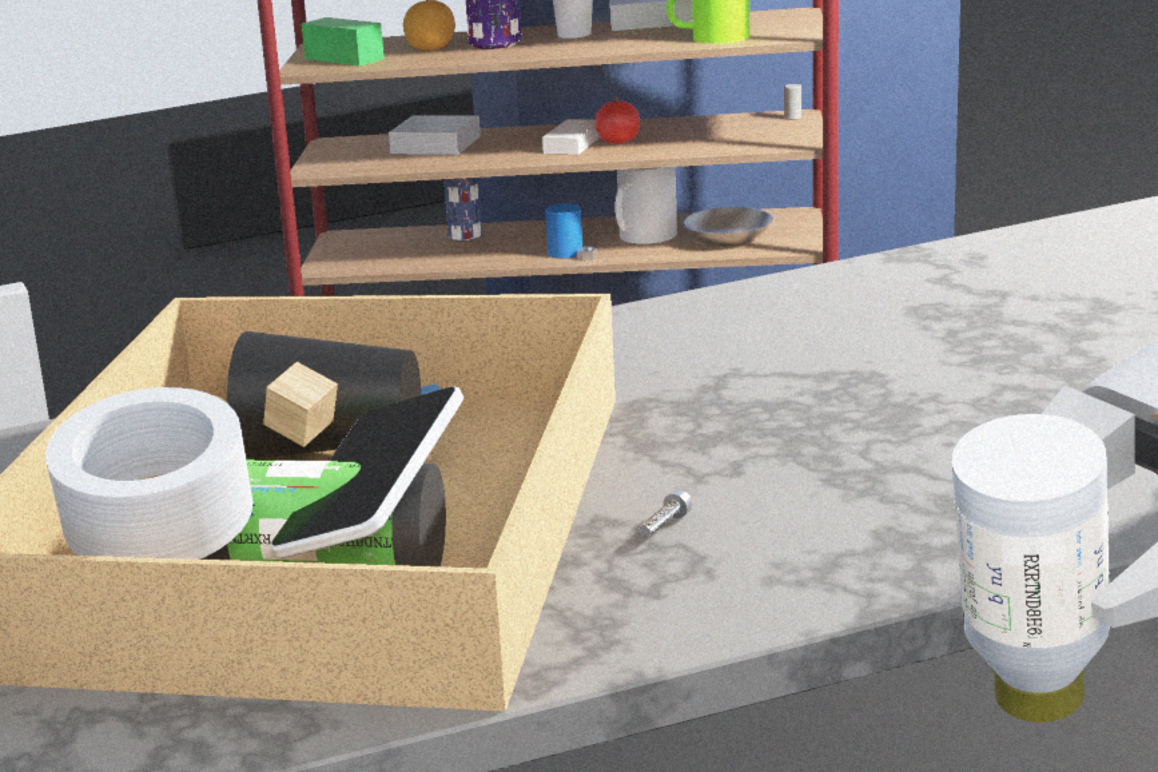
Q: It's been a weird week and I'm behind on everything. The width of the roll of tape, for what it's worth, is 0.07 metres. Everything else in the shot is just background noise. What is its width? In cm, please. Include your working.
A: Physical span ≈ 7.0 cm (from the question)
So the width is 7.0 cm.
